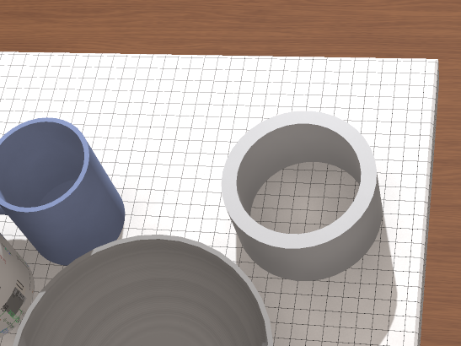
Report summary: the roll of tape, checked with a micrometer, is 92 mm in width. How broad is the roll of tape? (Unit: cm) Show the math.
True span ≈ 9.2 cm (as stated)
Answer: 9.2 cm
